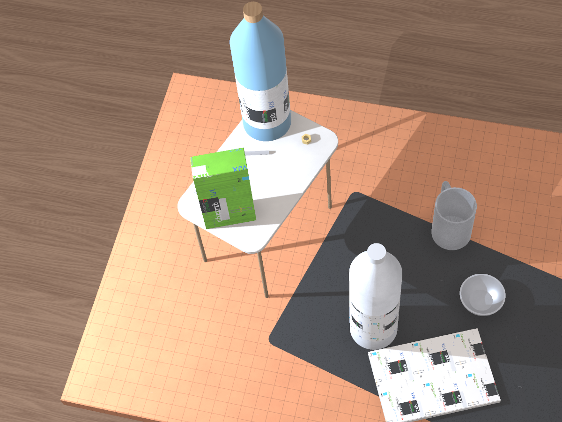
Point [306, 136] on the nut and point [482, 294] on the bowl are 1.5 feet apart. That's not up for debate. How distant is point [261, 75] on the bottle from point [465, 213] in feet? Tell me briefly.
Straight line: 1.8 feet.
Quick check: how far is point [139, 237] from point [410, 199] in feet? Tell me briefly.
Straight line: 1.8 feet.
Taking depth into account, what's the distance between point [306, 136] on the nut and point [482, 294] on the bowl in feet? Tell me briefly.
1.5 feet
